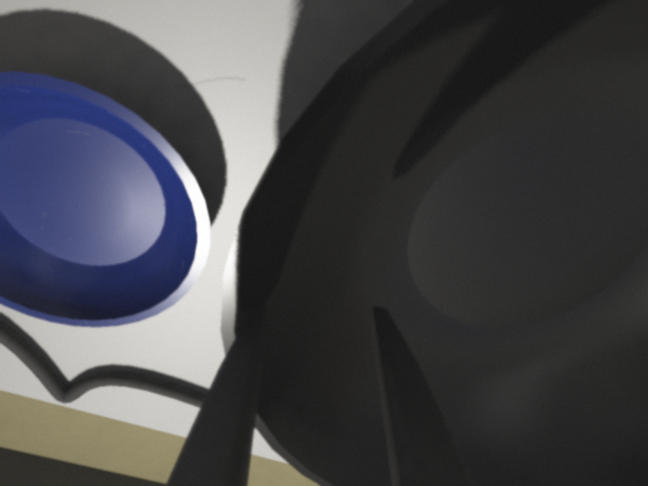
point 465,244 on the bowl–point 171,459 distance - 133.7 cm
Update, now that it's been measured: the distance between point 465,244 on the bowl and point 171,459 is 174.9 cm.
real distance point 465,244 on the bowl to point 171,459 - 174.9 cm
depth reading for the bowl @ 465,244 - 19.6 cm
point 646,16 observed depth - 13.2 cm
